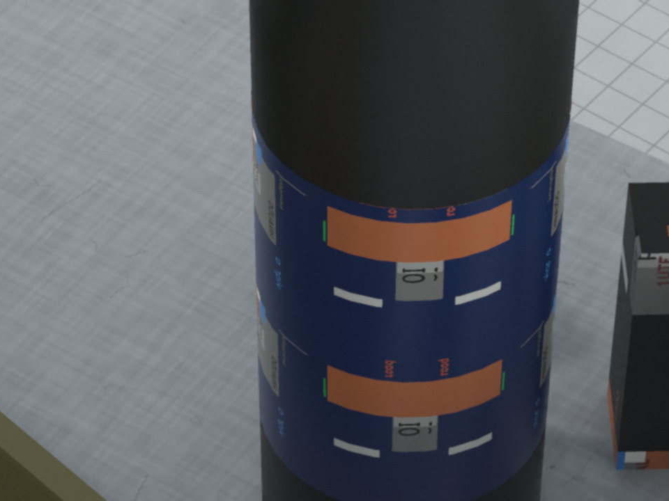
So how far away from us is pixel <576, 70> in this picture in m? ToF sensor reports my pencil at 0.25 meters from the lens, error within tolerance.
Somewhere near 0.94 meters.
